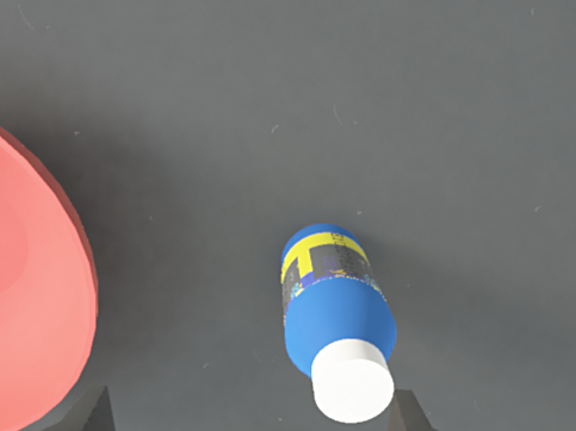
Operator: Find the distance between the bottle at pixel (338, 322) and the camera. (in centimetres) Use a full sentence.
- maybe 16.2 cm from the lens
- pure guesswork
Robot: The depth of the bottle at pixel (338, 322) is 18.8 cm.
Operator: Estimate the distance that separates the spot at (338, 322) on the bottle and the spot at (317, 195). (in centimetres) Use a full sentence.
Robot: The vector from the spot at (338, 322) on the bottle to the spot at (317, 195) has a length of 9.8 cm.
